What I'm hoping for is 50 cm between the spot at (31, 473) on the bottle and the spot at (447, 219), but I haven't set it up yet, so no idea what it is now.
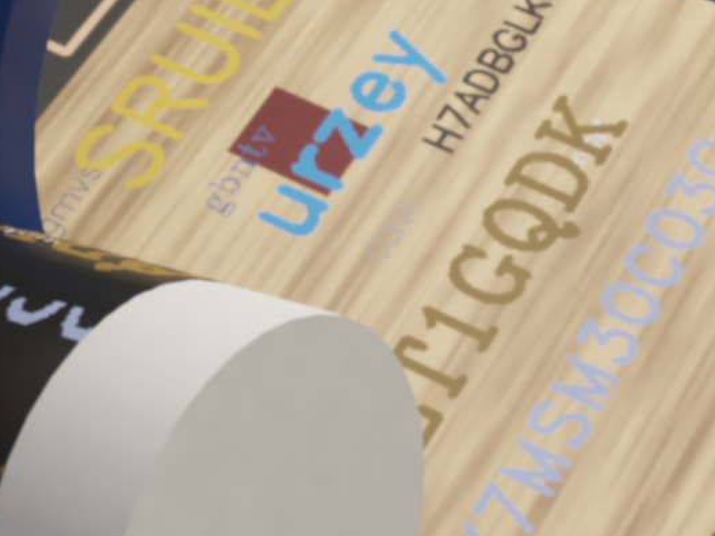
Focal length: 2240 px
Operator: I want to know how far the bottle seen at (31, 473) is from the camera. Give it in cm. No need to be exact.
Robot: Approximately 20 cm
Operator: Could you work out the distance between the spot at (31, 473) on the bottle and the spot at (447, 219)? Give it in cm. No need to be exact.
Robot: Approximately 51 cm
